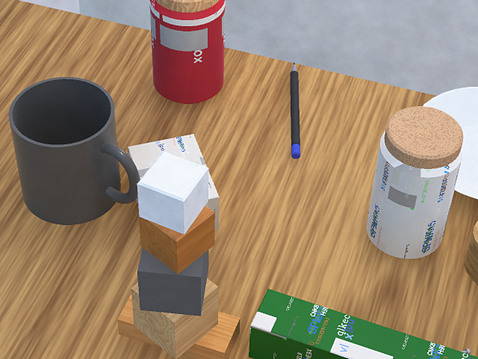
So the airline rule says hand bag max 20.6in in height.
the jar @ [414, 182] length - 5.4in
